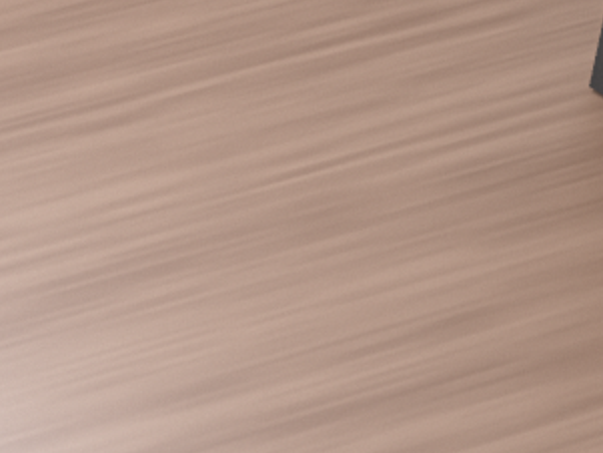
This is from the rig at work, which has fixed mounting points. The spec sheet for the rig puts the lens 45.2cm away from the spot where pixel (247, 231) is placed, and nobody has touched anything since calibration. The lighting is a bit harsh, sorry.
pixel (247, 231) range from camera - 45.2cm.
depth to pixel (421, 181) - 46.1cm.
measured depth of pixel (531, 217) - 45.3cm.
